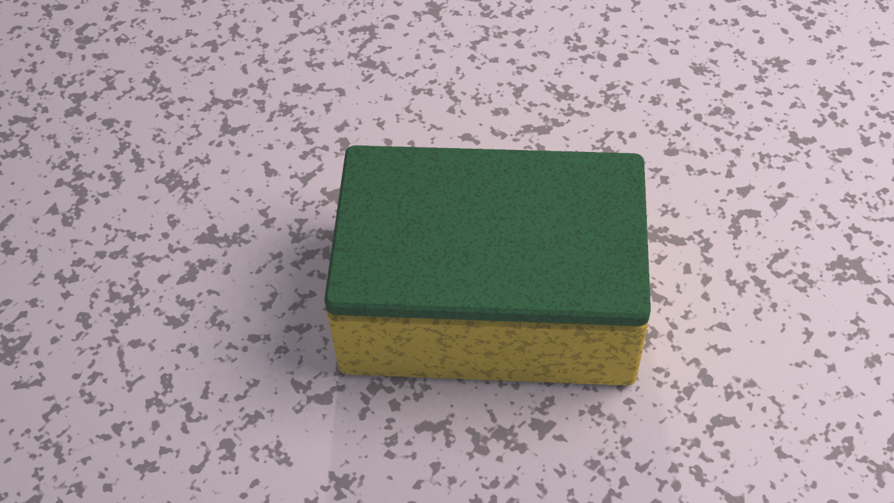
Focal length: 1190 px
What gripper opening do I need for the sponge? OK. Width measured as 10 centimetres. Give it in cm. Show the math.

Physical size ≈ 10.0 cm (your figure)
So the width is 10.0 cm.
